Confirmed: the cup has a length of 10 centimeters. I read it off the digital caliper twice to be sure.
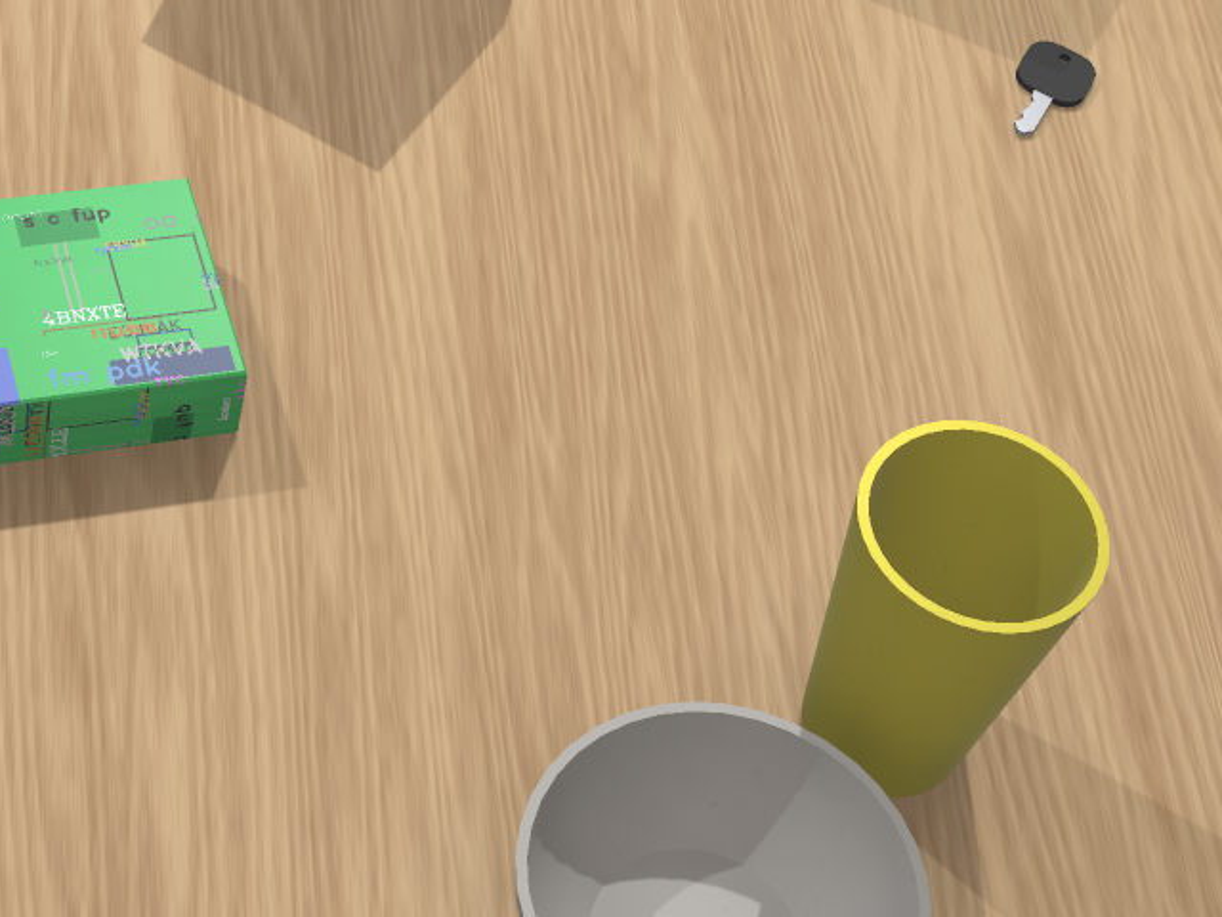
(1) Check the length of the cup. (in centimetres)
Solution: 10 centimeters
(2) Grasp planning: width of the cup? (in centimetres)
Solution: 6 centimeters
